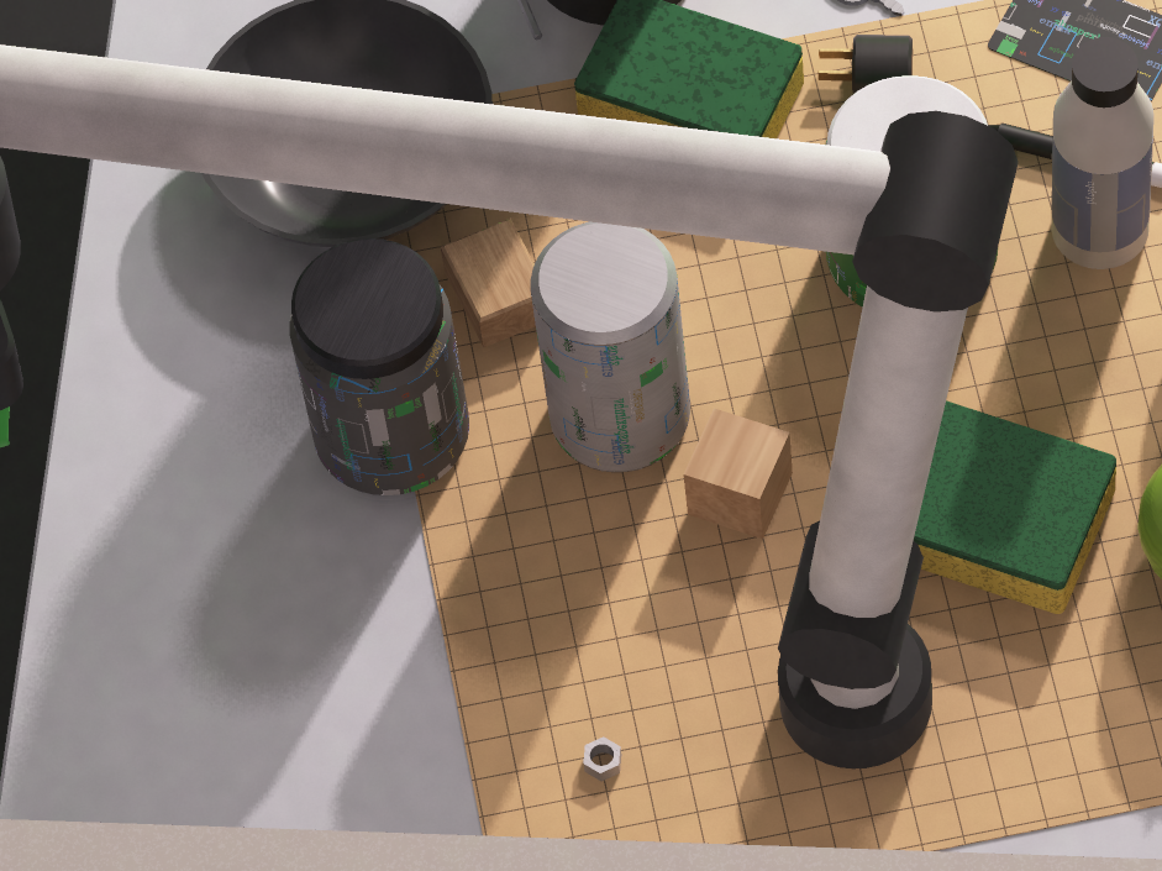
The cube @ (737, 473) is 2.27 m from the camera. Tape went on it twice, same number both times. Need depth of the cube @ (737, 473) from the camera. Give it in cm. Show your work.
Distance from the camera = 227.0 cm, as given
Answer: 227.0 cm
